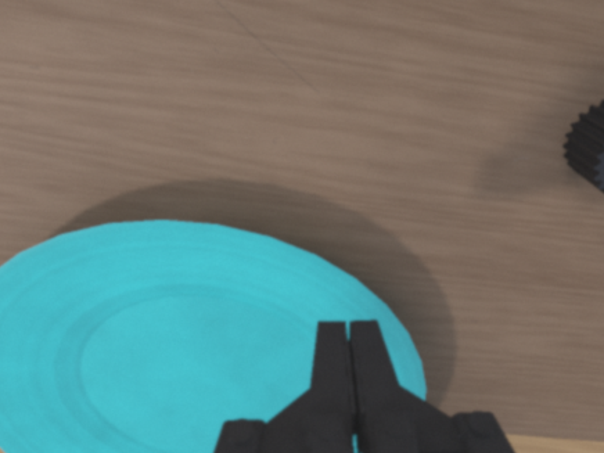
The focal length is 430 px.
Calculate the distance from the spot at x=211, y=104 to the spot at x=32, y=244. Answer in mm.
approximately 86 mm
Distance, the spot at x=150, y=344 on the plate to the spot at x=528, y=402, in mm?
approximately 175 mm
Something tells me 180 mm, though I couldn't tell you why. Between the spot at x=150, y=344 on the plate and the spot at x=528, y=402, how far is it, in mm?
approximately 175 mm
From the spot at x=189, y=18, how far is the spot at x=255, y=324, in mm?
approximately 109 mm
